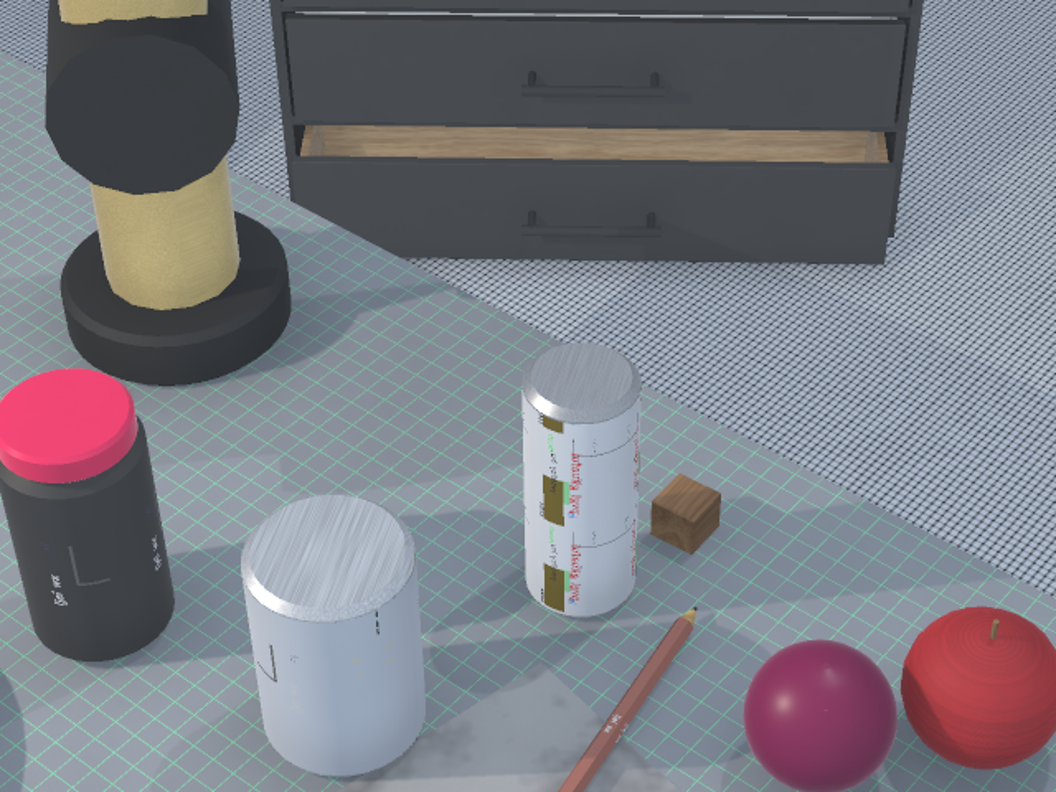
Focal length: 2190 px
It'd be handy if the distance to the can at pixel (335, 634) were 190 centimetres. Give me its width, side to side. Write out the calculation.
Distance ≈ 93.6 cm
Opposite edges: (253, 643), (420, 628)
Span in the image = √((420 − 253)² + (643 − 628)²) = 168 px
True span = distance × span in the image ÷ focal length = 93.6 × 168 ÷ 2190 = 7.2 cm
